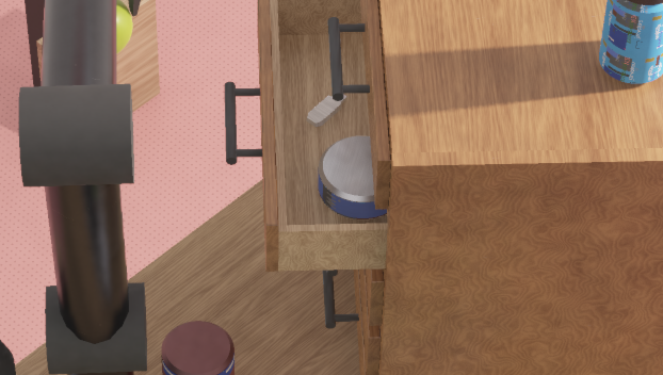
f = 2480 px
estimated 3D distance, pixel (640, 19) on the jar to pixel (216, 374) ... 0.59 meters
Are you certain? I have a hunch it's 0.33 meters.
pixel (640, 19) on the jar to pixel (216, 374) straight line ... 0.59 meters
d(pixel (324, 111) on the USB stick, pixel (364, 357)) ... 0.26 meters
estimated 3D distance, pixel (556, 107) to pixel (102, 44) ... 0.42 meters
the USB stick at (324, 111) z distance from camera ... 2.47 meters
